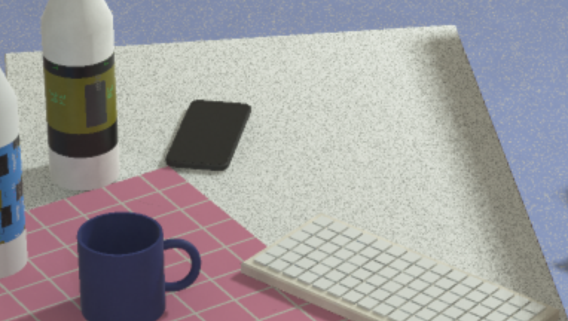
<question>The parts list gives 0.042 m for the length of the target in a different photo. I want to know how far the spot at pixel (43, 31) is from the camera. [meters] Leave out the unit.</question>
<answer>2.89</answer>
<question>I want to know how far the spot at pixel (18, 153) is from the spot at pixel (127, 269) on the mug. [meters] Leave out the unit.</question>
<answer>0.18</answer>
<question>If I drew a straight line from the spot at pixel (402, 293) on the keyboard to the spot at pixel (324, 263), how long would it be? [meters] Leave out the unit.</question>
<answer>0.09</answer>
